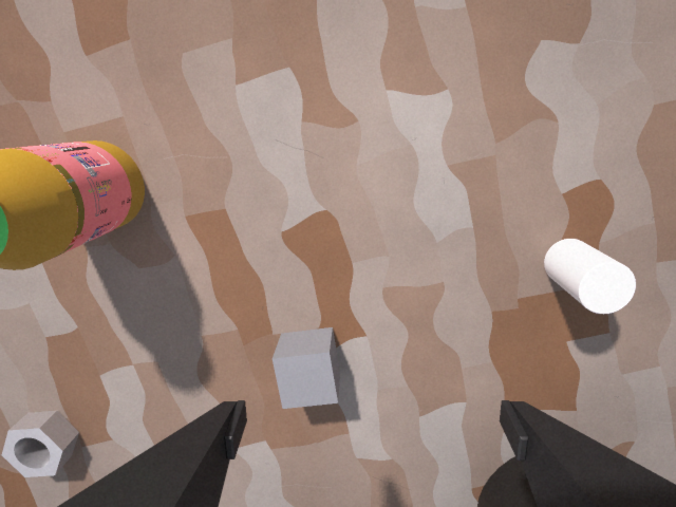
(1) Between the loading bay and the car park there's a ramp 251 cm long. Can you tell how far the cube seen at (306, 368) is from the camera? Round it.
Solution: 24 cm
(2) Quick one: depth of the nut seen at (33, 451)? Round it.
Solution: 28 cm
